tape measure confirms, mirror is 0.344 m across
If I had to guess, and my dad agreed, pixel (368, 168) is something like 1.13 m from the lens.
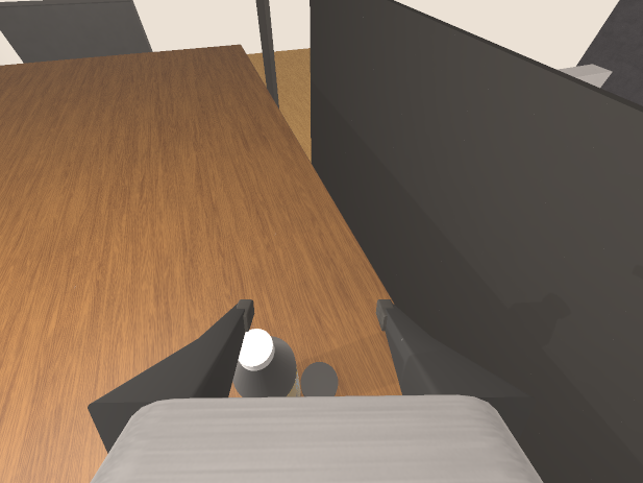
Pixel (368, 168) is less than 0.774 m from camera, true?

Nope.

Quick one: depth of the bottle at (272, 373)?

0.239 m.

